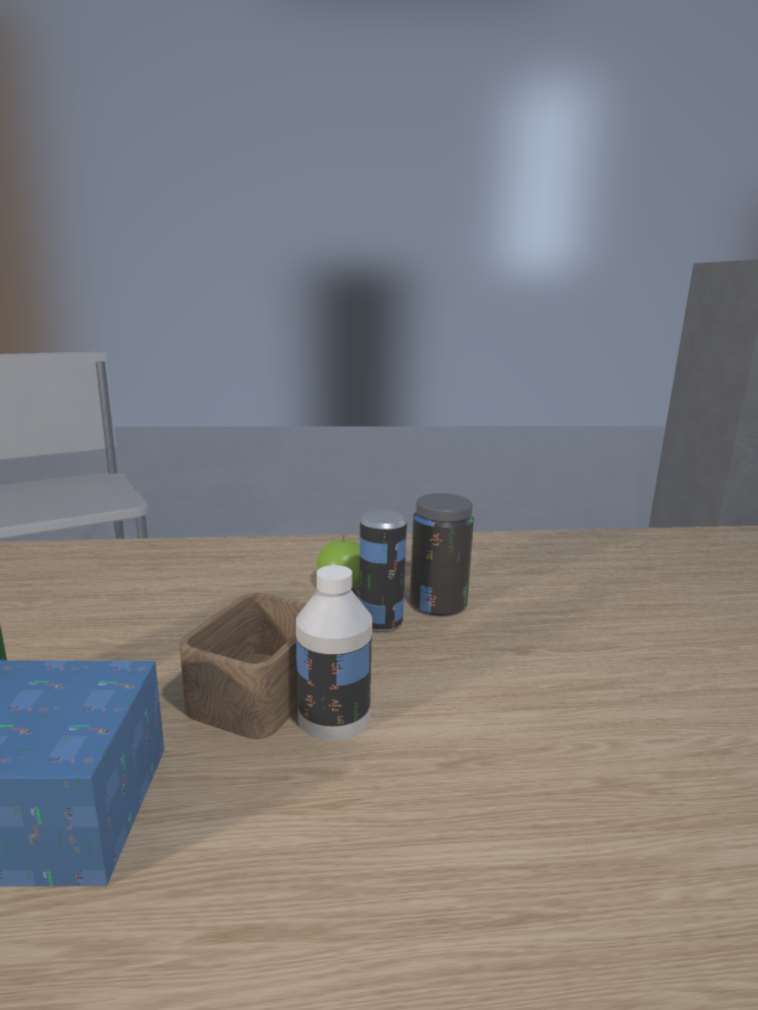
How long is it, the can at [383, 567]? about 140 millimeters
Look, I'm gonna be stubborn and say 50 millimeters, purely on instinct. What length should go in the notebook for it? about 140 millimeters
